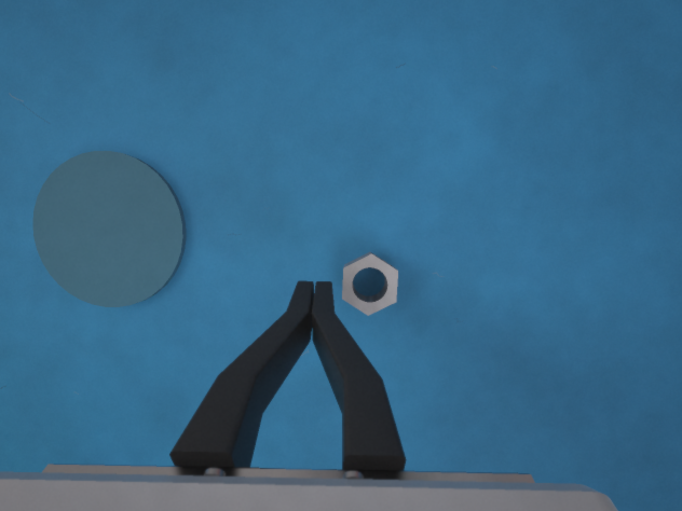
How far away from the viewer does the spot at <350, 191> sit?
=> Approx. 7.4 inches
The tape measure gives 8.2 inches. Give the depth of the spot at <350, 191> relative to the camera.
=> 8.2 inches
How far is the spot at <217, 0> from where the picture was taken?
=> Approx. 7.9 inches
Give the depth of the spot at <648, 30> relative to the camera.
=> Approx. 7.5 inches
